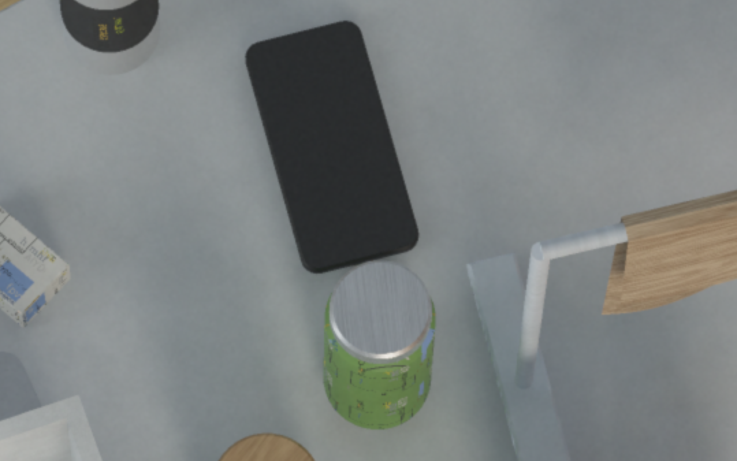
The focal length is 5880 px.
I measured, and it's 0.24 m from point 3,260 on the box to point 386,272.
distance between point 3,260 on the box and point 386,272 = 0.24 m
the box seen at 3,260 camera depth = 3.26 m
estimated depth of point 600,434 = 3.26 m
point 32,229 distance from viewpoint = 3.29 m
